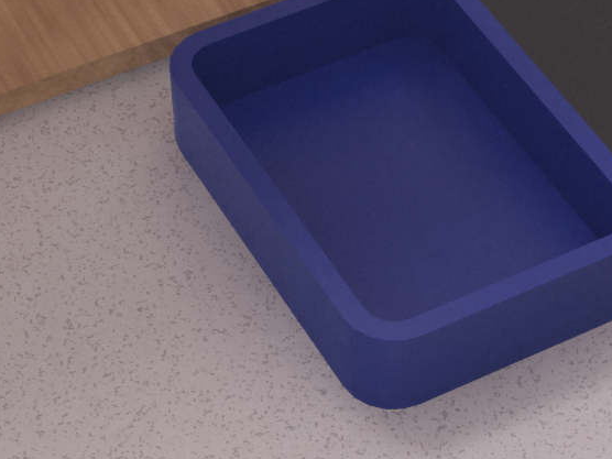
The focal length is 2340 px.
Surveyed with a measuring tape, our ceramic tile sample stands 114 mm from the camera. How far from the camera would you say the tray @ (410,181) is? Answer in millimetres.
739
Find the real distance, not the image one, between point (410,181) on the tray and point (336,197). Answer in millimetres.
24
